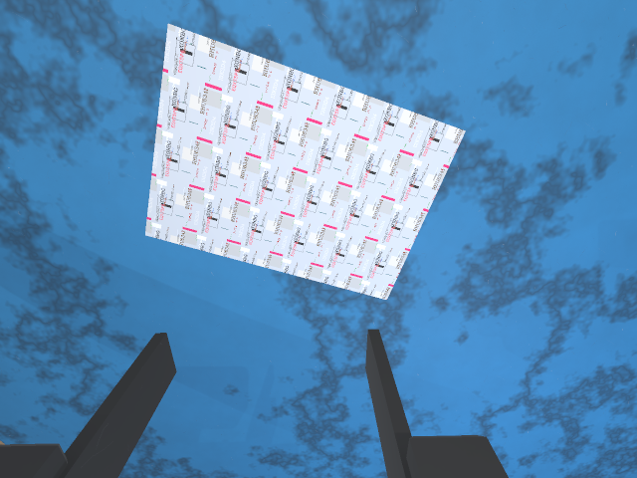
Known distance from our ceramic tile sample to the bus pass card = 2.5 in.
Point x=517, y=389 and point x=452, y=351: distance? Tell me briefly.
Looks like 5.2 in.
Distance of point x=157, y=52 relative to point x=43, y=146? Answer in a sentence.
I get 6.1 in.
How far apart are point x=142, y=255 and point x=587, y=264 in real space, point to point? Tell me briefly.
Estimated: 21 in.
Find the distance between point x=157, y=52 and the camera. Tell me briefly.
About 10.4 in from the camera.
